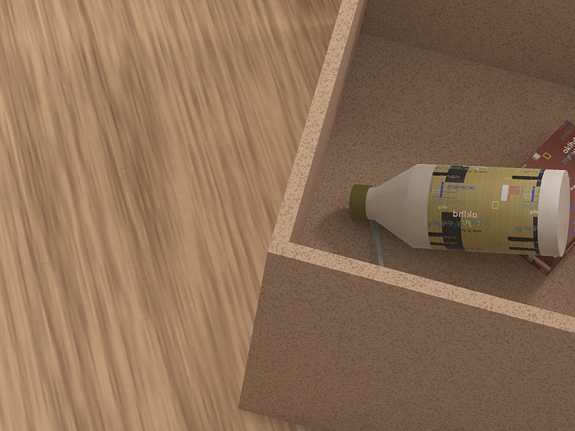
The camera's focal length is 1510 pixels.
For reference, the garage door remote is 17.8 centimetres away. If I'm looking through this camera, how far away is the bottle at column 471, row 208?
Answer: 115.8 centimetres
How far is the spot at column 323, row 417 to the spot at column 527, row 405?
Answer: 16.1 centimetres
